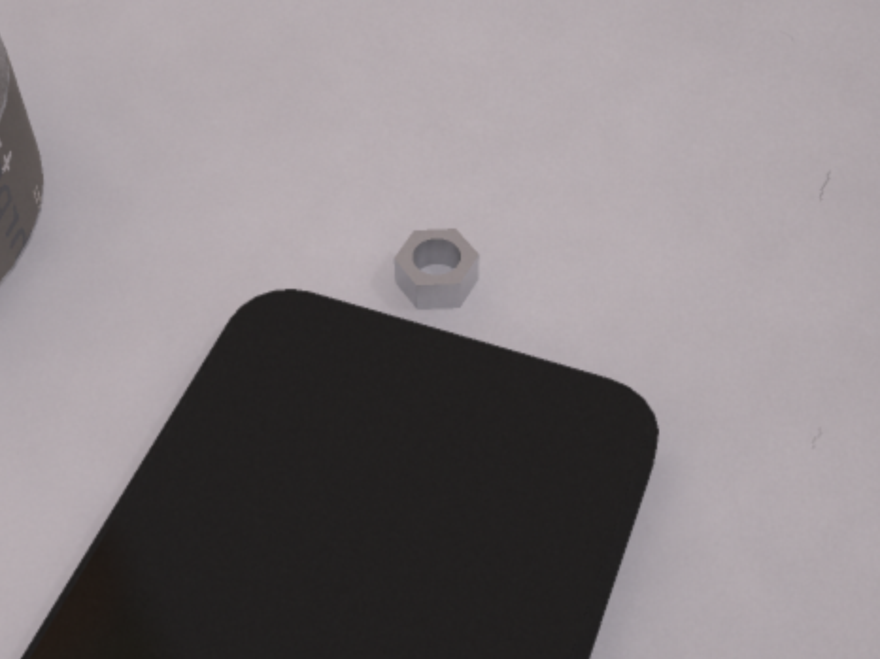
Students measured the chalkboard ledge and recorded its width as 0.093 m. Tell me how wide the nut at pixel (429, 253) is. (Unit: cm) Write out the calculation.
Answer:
Depth ≈ 23.4 cm
Opposite edges: (395, 269), (478, 269)
Span in pixels = 478 − 395 = 83 px
Focal length ≈ 1360 px
Real span = depth × span in pixels / focal length = 23.4 × 83 / 1360 = 1.4 cm
